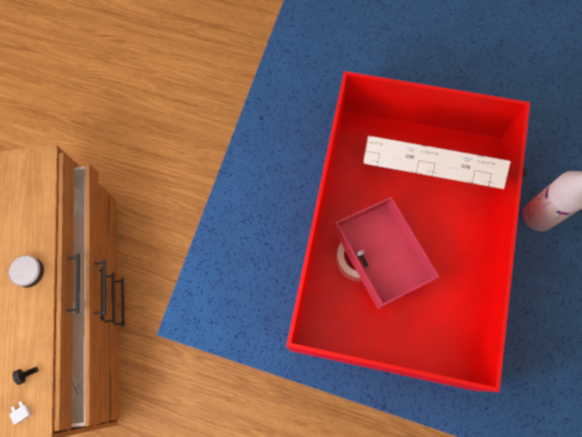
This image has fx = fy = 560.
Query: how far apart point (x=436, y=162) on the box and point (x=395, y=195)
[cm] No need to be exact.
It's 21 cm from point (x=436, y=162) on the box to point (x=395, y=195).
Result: 21 cm
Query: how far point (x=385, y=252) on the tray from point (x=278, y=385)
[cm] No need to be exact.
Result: 88 cm
